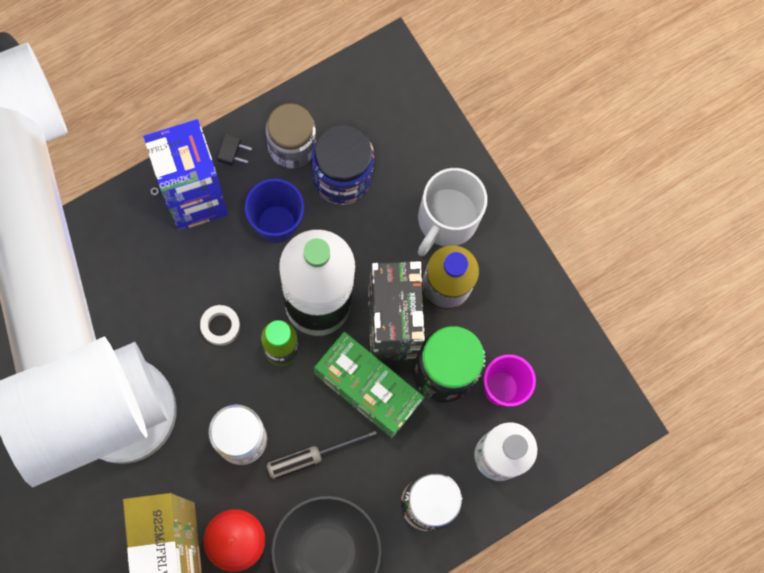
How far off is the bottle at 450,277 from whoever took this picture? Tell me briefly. Along the camera's viewing axis, the bottle at 450,277 is 1.65 m out.
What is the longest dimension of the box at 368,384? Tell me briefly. The true length of the box at 368,384, not its pixel size, is 0.13 m.
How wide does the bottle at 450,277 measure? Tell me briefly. The span of the bottle at 450,277 from edge to edge is 0.06 m.
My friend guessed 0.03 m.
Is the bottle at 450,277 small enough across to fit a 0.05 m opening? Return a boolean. False
